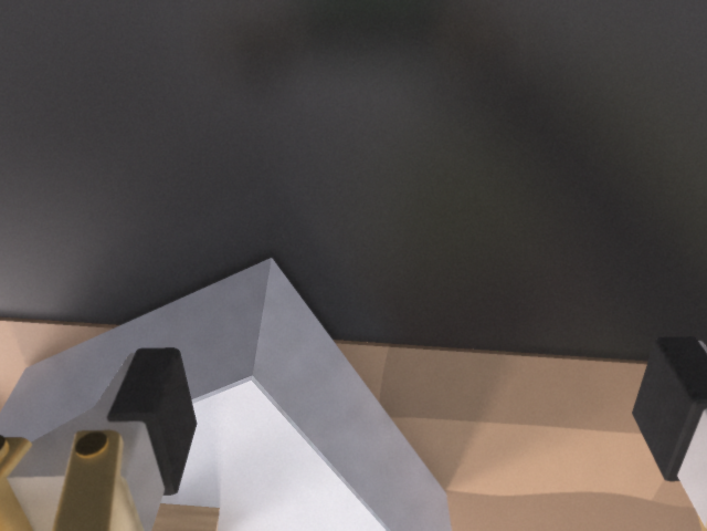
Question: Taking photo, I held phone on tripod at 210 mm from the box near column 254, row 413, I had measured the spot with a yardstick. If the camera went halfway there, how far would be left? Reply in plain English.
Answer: That would be 105 mm.

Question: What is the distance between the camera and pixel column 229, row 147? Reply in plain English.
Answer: Seen from the camera, pixel column 229, row 147 lies at a depth of 229 mm.

